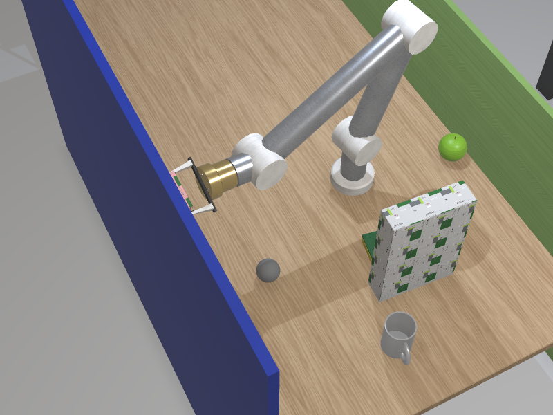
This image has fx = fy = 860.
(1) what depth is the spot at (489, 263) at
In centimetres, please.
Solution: approx. 206 cm
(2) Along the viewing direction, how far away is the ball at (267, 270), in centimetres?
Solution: approx. 199 cm
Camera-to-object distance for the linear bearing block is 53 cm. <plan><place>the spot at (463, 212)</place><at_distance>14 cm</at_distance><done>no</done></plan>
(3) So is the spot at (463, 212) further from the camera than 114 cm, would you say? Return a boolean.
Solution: true
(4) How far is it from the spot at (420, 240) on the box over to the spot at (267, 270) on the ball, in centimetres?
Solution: approx. 37 cm
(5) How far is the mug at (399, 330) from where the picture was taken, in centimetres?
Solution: approx. 195 cm
